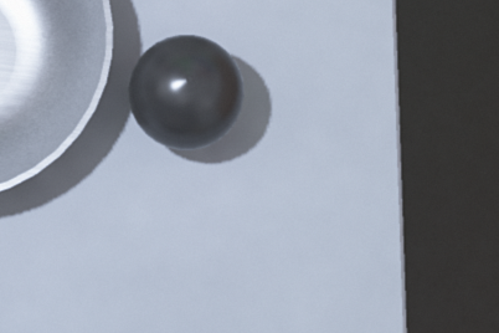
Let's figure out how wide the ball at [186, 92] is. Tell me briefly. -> Somewhere near 5.5cm.
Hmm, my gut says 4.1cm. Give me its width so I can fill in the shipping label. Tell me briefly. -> Approximately 5.5cm.
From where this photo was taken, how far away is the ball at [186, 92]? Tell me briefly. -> I'd say 95.1cm.
